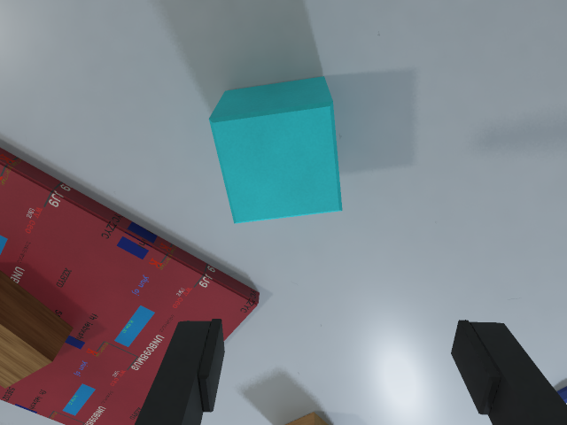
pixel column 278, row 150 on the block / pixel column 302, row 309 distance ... 0.119m
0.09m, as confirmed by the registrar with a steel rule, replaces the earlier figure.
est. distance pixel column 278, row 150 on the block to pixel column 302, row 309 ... 0.09m
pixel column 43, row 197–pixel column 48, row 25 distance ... 0.056m
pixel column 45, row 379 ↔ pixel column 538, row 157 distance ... 0.224m
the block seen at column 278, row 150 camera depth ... 0.105m
